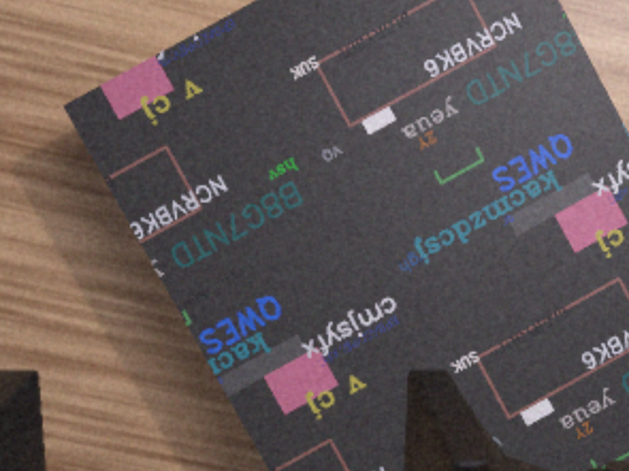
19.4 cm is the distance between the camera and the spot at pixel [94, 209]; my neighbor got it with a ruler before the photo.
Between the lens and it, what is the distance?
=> 19.4 cm
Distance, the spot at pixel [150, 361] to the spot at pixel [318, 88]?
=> 8.1 cm
